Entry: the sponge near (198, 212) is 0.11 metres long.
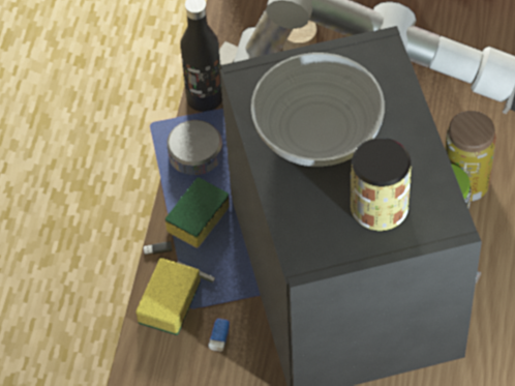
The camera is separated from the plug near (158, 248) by 2.91 metres.
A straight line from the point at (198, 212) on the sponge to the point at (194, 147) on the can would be 0.14 metres long.
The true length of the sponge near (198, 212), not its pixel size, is 0.11 metres.
